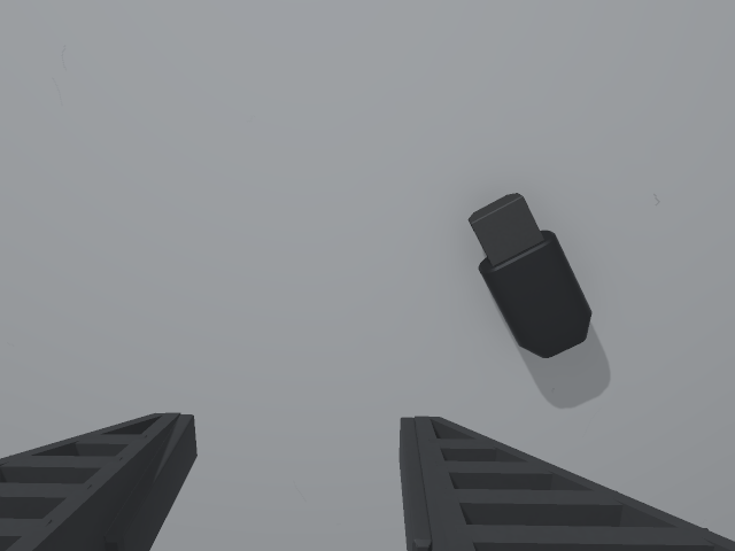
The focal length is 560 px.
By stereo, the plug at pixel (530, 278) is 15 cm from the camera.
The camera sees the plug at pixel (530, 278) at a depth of 15 cm.
